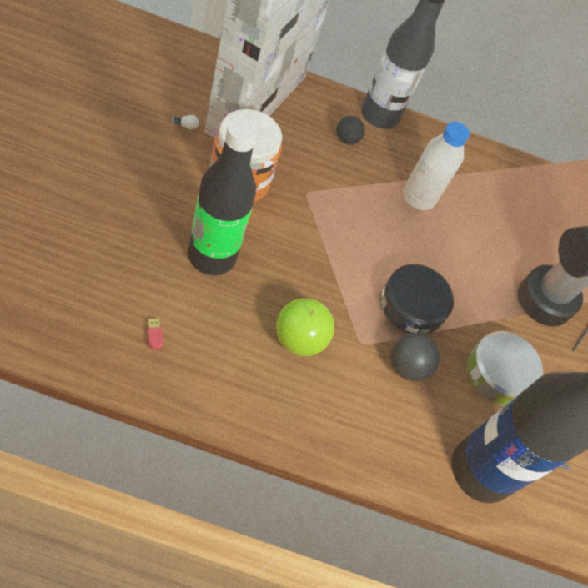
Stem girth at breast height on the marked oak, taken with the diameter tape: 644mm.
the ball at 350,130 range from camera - 1034mm
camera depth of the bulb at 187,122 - 1002mm
